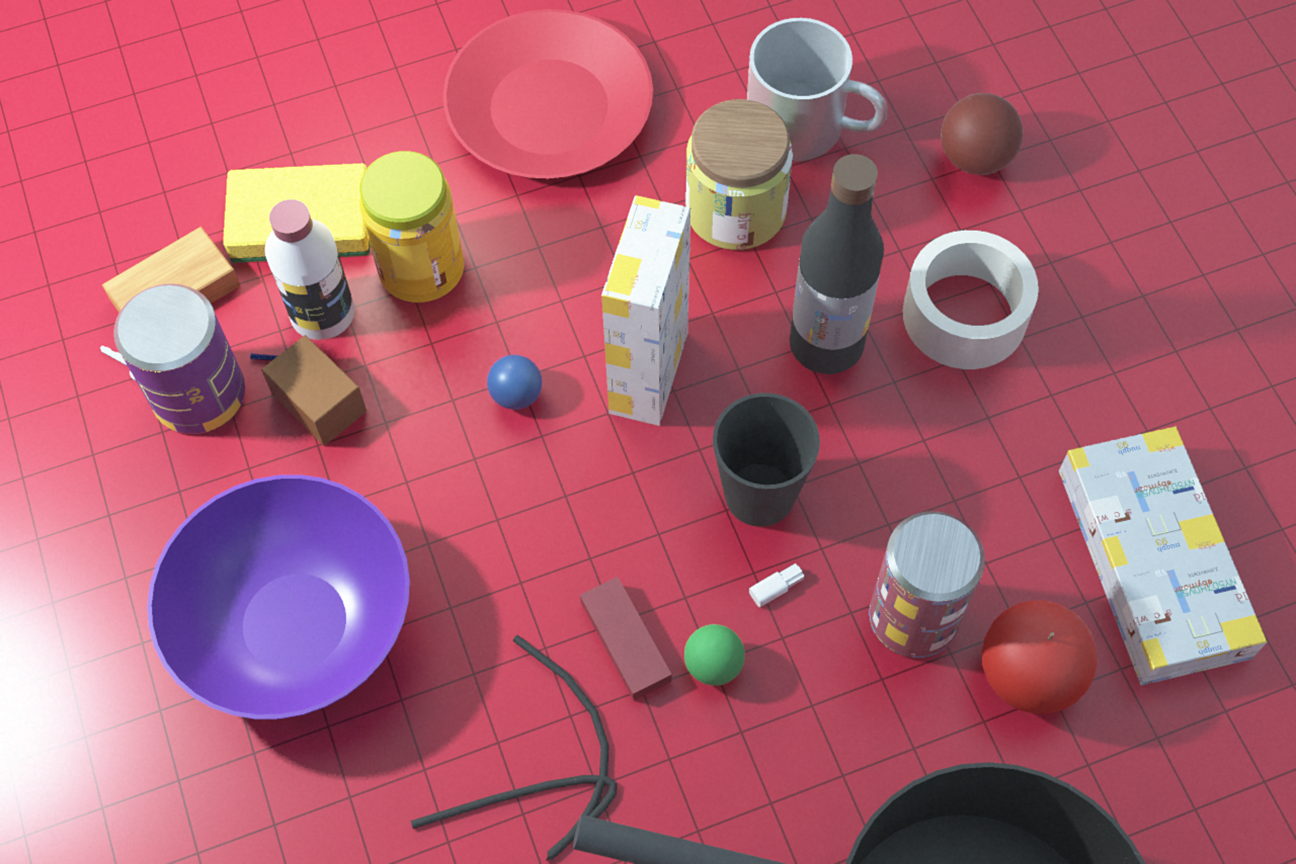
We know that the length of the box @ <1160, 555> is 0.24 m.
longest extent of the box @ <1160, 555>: 0.24 m.
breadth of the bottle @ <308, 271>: 0.07 m.
